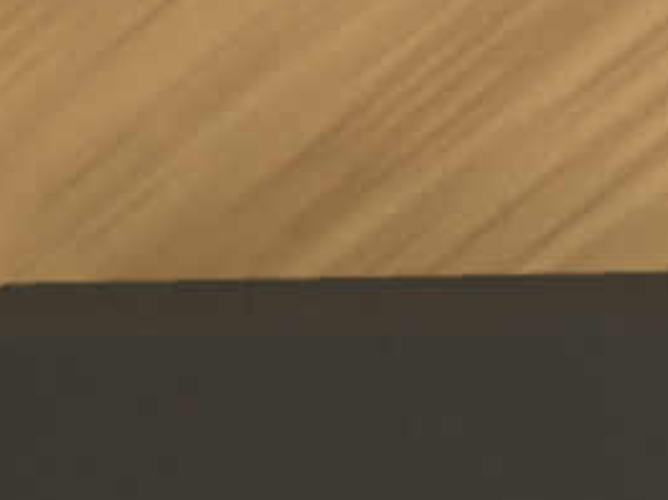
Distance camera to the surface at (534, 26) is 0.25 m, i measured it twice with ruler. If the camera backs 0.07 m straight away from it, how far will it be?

That would be 0.32 m.

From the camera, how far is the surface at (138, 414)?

Depth: 0.201 m.

